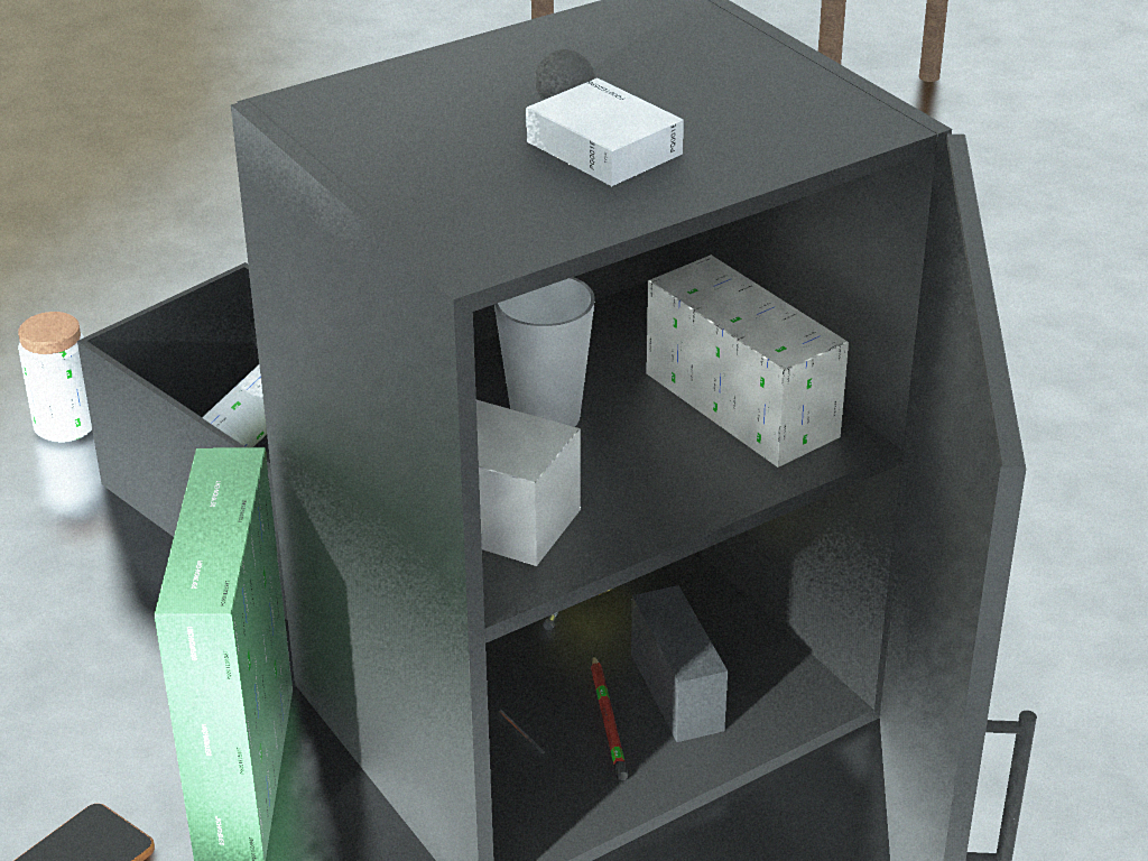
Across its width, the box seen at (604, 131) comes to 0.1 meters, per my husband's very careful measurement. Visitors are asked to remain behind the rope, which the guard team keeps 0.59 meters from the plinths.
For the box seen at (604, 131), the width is 0.1 meters.
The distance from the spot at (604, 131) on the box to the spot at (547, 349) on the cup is 0.24 meters.
